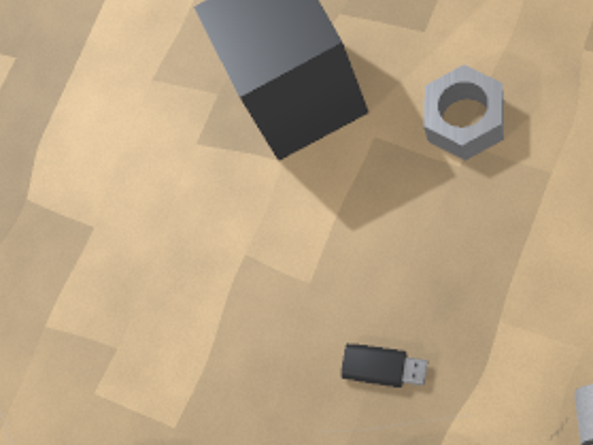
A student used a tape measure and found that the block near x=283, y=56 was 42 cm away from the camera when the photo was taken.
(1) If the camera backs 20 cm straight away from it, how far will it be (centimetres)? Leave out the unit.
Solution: 62
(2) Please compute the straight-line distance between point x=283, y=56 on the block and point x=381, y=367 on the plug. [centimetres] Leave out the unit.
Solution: 12.3
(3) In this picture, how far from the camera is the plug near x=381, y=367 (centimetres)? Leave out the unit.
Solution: 42.9
